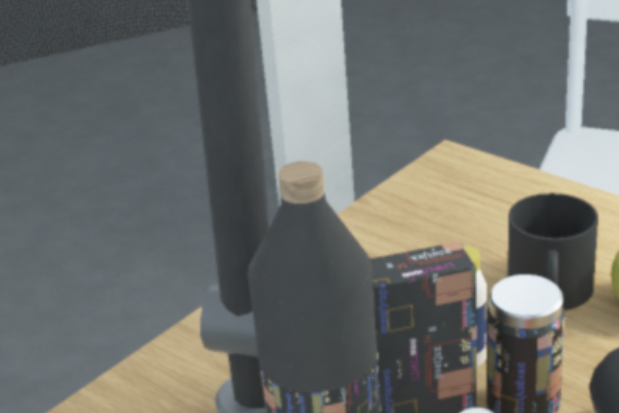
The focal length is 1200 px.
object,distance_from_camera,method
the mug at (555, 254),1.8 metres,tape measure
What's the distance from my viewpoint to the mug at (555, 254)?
Depth: 1.8 metres.
